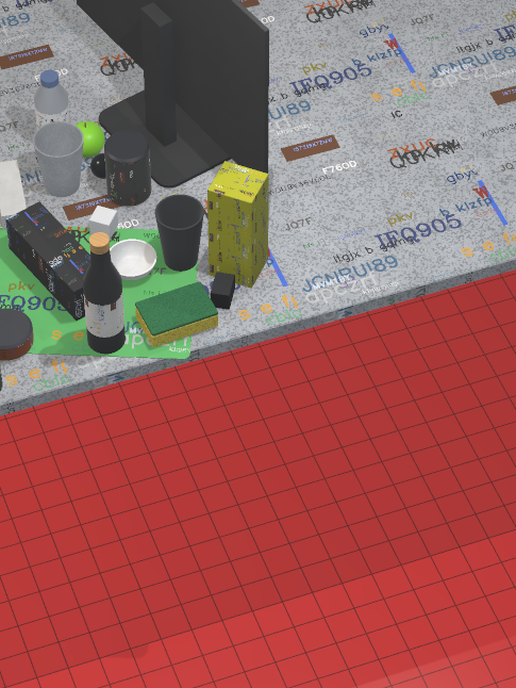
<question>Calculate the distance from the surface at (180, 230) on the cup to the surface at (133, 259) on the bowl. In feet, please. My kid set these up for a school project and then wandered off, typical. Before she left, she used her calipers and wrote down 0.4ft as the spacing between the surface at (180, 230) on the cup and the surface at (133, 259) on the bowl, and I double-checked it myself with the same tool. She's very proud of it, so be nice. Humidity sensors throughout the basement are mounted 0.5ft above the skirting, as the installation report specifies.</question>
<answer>0.4</answer>
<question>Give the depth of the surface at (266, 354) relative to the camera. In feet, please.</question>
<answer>13.7</answer>
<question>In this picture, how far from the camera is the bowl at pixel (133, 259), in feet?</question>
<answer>11.4</answer>
